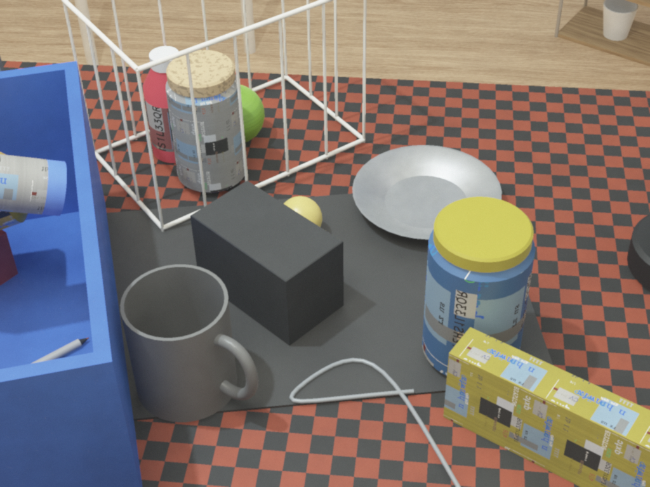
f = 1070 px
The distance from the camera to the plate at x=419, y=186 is 43.4 inches.
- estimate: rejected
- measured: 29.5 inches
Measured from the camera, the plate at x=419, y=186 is 29.5 inches away.
